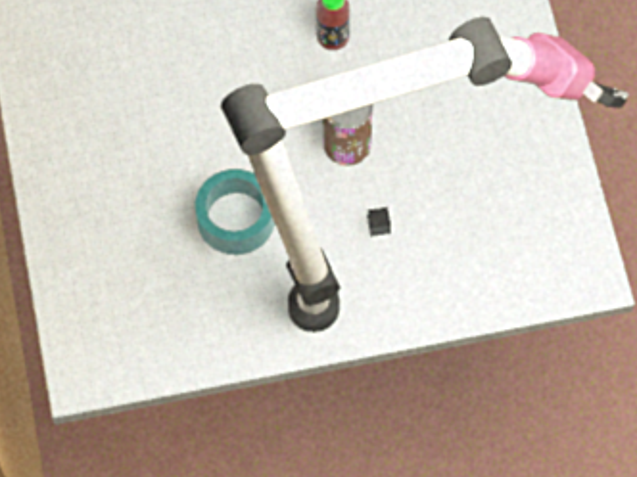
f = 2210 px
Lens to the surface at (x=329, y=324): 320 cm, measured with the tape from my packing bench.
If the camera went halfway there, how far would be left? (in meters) 1.6 m
